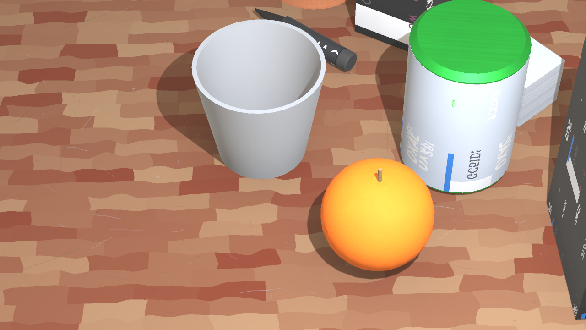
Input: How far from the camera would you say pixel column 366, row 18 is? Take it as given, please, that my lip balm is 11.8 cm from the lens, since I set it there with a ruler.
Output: ~88.5 cm
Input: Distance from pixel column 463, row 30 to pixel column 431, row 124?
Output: ~6.1 cm
